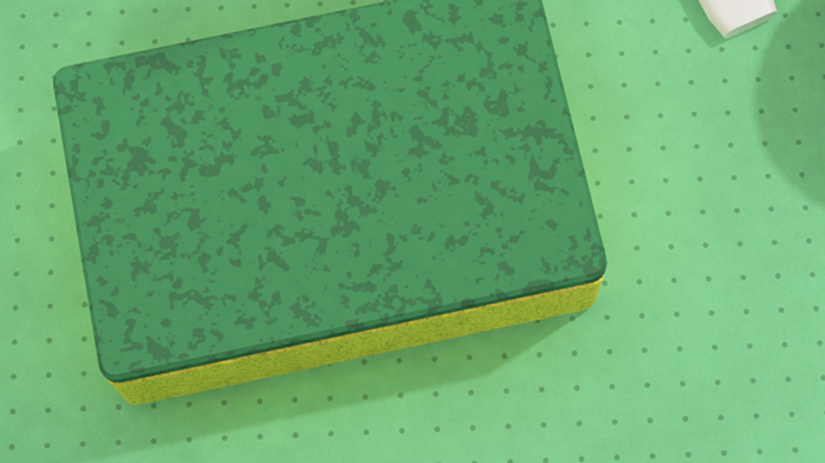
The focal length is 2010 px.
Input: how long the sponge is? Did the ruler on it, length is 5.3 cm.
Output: It's 5.3 cm long.
